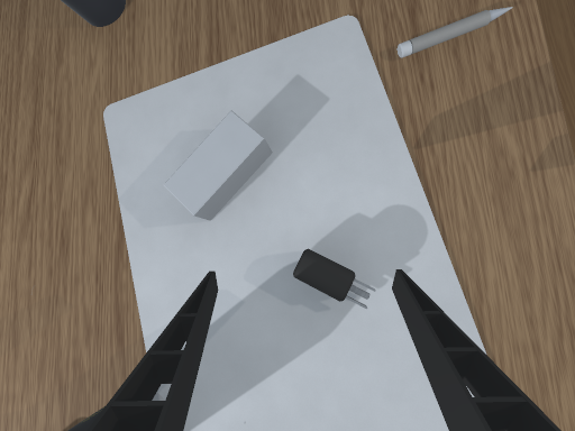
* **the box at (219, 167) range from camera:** 8.3 inches
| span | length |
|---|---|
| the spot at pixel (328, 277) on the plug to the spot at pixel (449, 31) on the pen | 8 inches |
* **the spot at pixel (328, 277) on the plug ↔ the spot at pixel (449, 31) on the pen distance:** 8 inches
